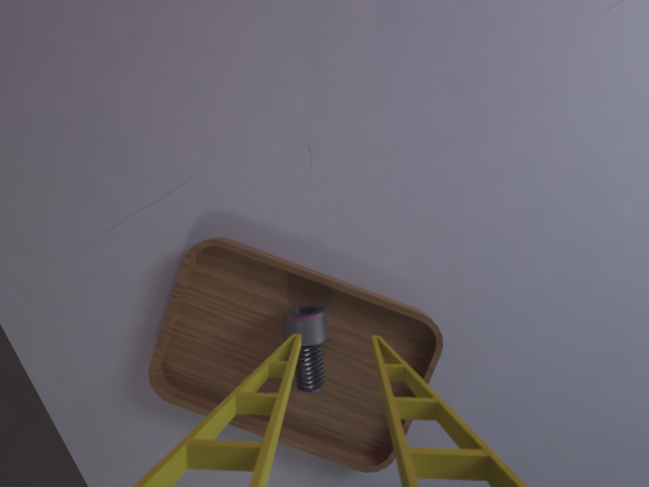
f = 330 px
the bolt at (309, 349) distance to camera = 21 centimetres
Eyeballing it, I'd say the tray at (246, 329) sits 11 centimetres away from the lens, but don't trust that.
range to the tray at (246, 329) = 24 centimetres
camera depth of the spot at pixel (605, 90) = 22 centimetres
